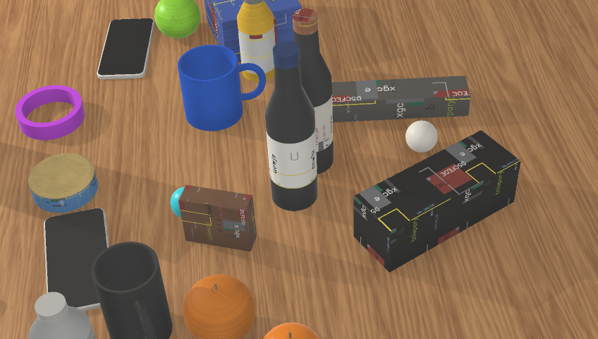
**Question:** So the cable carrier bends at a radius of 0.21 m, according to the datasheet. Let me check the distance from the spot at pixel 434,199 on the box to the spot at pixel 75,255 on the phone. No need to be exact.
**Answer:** 0.44 m

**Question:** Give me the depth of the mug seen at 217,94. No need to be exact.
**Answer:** 1.25 m

